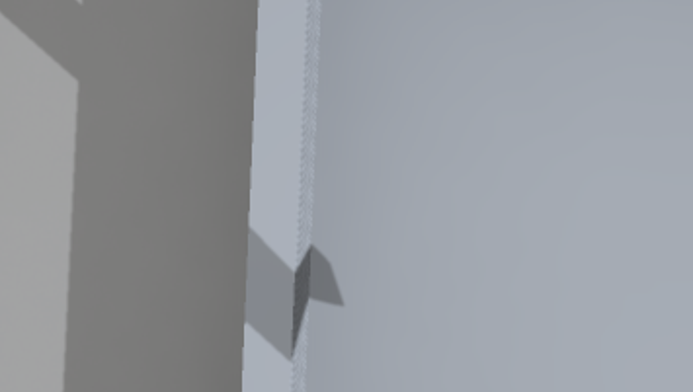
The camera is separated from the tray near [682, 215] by 11.3 cm.
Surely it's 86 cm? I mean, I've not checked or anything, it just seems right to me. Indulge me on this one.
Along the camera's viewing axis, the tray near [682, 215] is 11.3 cm out.
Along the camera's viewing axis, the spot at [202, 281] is 12 cm out.
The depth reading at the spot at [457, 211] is 11.5 cm.
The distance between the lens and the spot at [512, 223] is 11.5 cm.
